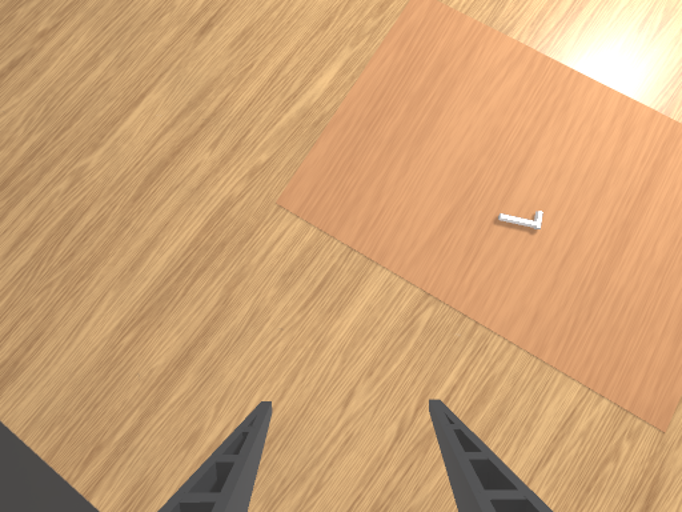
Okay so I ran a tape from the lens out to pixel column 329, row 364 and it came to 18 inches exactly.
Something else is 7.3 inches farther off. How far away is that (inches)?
25.3 inches
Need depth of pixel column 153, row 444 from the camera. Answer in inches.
17.4 inches
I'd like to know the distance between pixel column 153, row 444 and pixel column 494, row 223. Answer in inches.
17.6 inches
